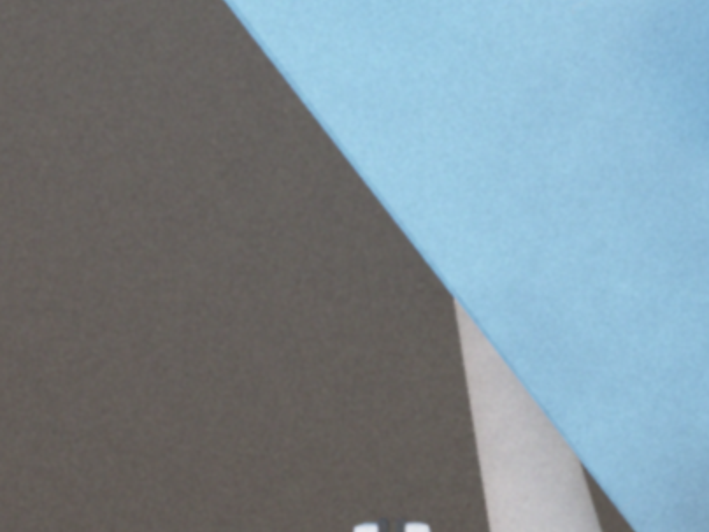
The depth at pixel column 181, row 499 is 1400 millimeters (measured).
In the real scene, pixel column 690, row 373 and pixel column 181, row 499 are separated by 1295 millimeters, point to point.
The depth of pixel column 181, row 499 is 1400 millimeters.
